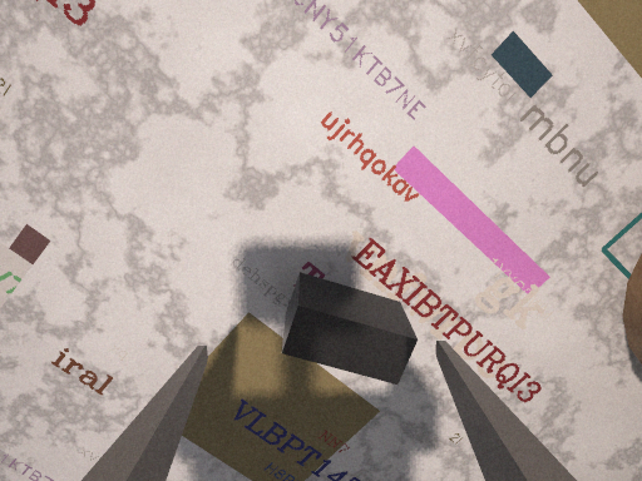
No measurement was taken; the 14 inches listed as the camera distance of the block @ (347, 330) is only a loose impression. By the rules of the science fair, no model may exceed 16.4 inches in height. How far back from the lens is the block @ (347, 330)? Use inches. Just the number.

7.3

